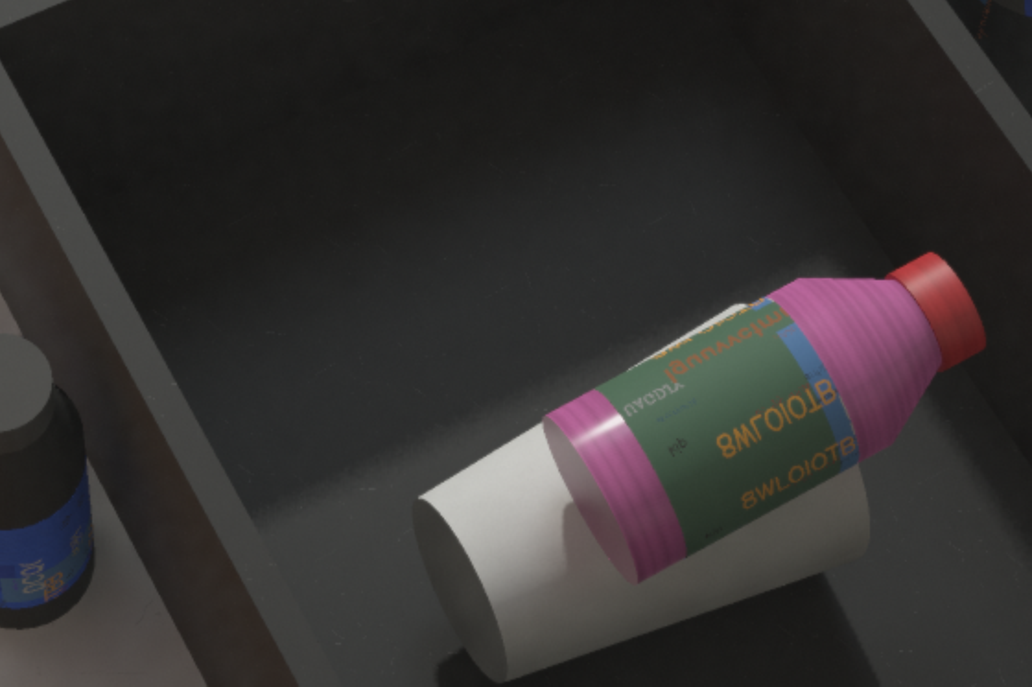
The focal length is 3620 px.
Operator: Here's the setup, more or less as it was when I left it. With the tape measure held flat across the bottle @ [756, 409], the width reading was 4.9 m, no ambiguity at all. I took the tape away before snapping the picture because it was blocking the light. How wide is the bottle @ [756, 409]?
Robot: 4.9 m can't be right. It looks like about 4.9 cm.
